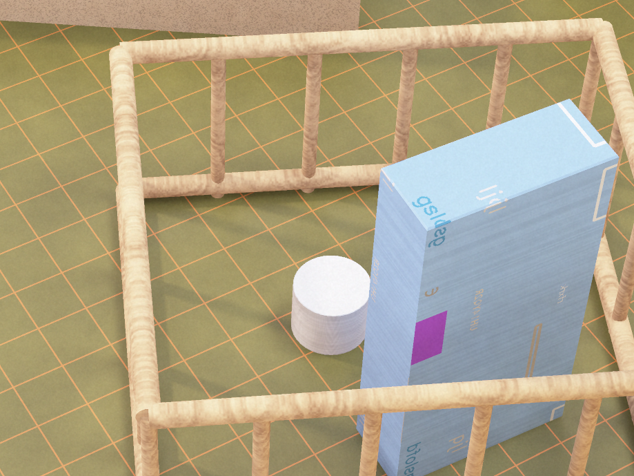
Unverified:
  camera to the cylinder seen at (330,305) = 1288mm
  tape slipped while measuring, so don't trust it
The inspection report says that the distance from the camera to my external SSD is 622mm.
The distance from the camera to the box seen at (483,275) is 889mm.
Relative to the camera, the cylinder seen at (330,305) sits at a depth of 1016mm.
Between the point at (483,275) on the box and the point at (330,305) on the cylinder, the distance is 143mm.
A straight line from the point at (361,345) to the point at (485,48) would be 230mm long.
